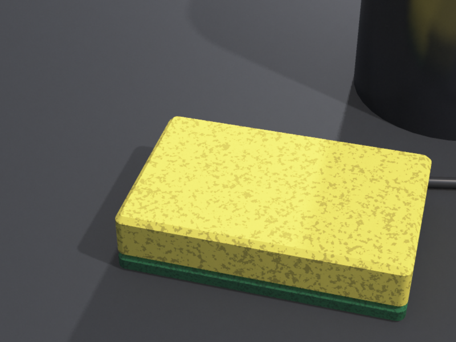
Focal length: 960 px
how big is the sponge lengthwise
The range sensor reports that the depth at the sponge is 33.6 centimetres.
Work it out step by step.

Distance from the camera ≈ 33.6 cm (your figure)
Opposite edges: (130, 189), (418, 239)
Size in the image = sqrt((418 - 130)^2 + (239 - 189)^2) = 292 px
Physical size = distance from the camera * size in the image / focal length = 33.6 * 292 / 960 = 10.2 cm
